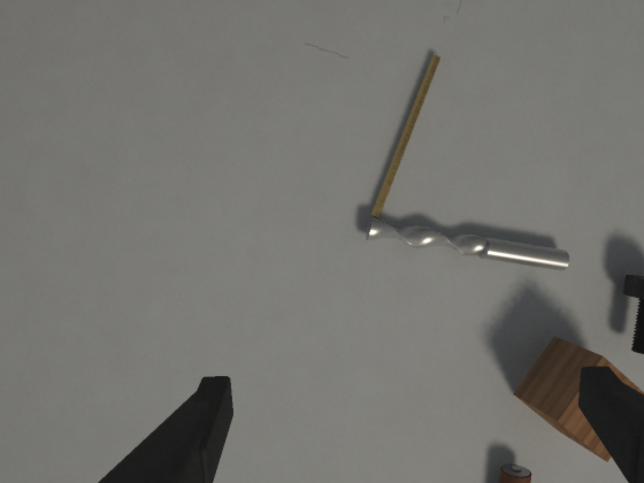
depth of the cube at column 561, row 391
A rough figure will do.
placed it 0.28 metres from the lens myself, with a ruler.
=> It's 0.28 metres, as stated.
